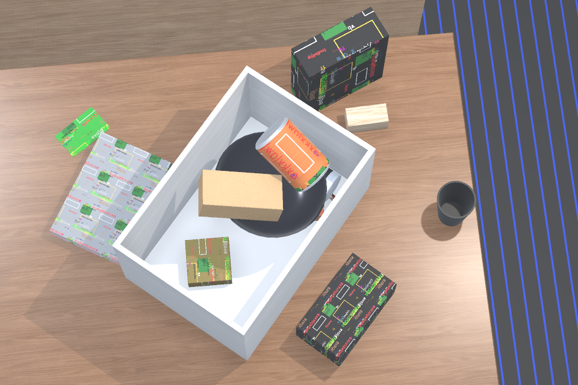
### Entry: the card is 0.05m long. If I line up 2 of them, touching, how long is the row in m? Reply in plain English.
Going by the figure you gave, it's 0.1m.

